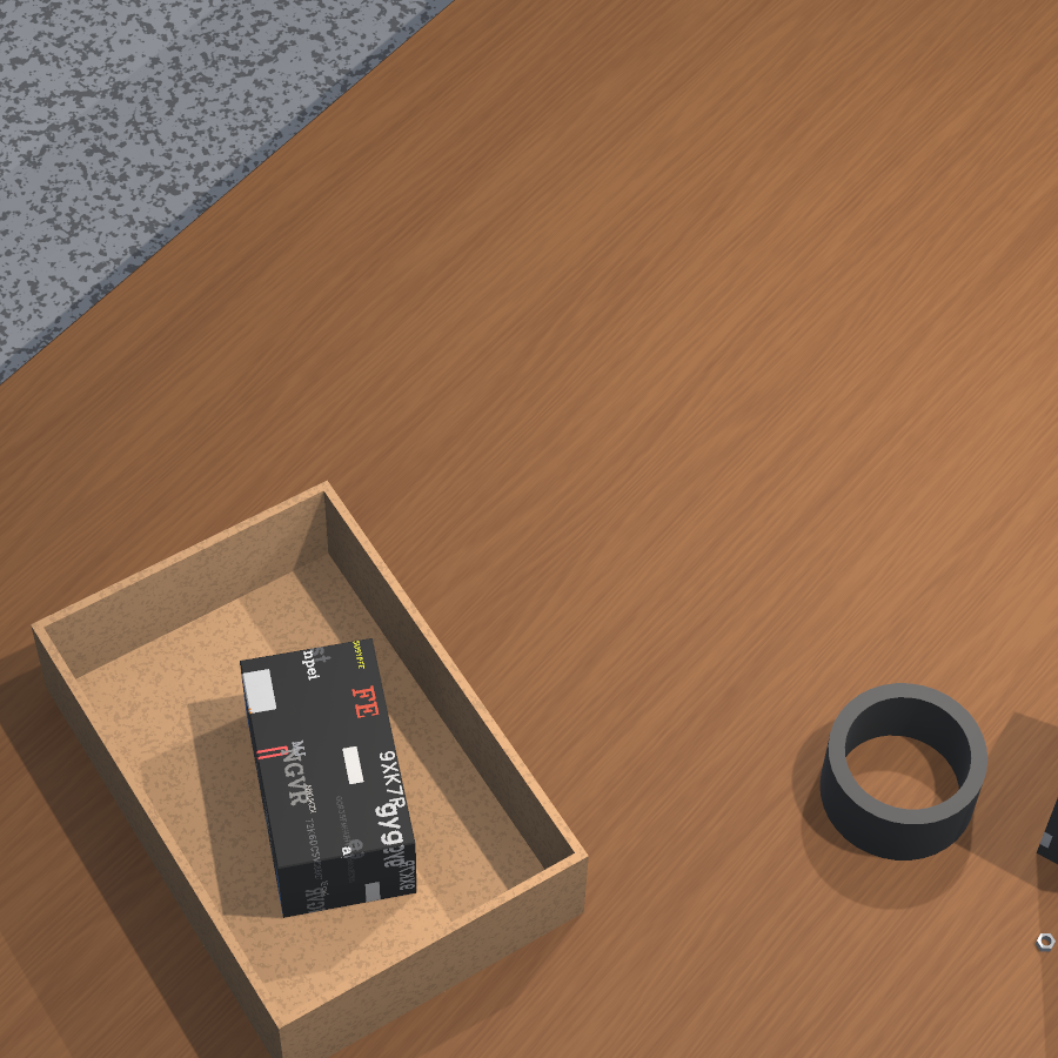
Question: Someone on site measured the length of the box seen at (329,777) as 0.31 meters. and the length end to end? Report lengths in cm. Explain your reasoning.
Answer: Physical size ≈ 31.0 cm, as given
There's nothing to calculate: the length is 31.0 cm.
